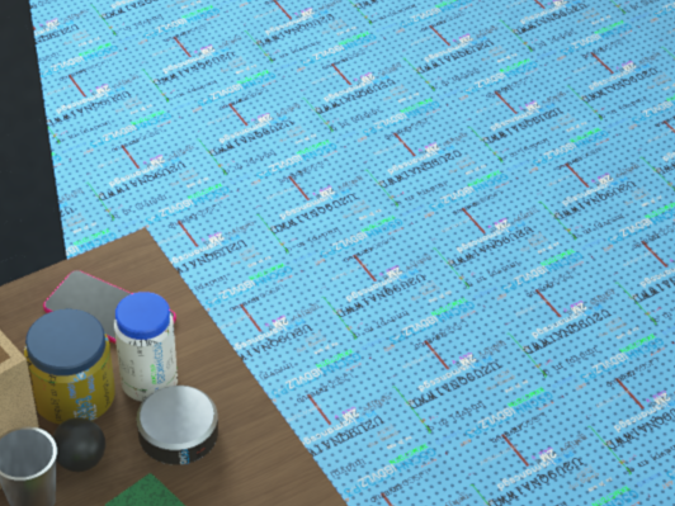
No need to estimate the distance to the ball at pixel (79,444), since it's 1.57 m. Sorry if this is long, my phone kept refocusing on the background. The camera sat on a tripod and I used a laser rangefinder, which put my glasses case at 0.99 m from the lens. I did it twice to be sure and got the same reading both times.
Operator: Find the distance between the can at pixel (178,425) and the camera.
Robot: 1.6 m.
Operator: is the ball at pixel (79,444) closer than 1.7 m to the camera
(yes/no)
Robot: yes
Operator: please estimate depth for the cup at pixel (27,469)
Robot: It's 1.58 m away.
